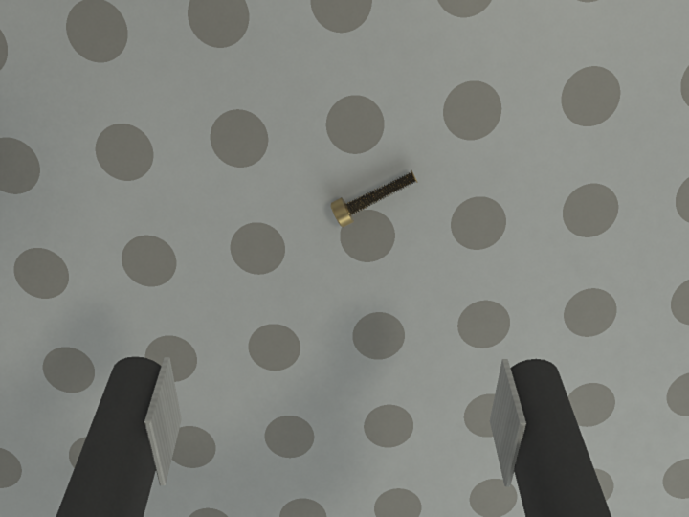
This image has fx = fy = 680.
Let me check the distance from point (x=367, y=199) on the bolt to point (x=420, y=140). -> About 1.1 inches.
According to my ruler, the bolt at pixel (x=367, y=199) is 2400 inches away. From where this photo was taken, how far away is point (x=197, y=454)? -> The camera is 10.5 inches from point (x=197, y=454).
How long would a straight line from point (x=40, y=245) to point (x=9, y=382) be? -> Close to 2.3 inches.
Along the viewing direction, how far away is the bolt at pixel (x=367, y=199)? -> It looks closer to 9 inches, so I'd double-check that 2400 inches.
